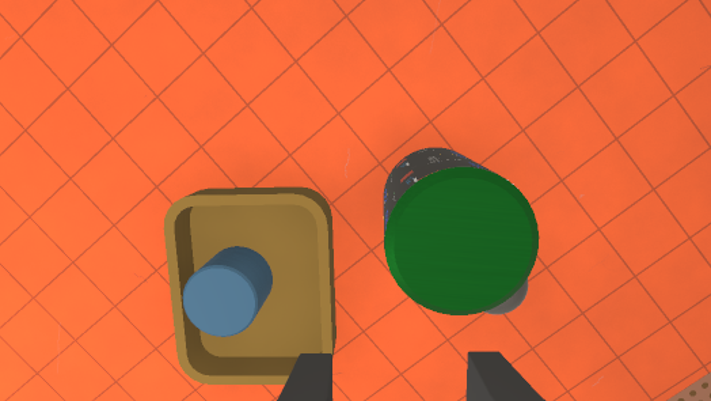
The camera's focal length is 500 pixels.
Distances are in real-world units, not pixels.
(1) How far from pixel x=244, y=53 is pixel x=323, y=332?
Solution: Approximately 7.3 inches
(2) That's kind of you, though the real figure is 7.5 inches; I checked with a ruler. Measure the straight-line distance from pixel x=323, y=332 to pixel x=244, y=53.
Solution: 7.5 inches
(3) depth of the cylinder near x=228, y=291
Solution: Approximately 12.1 inches
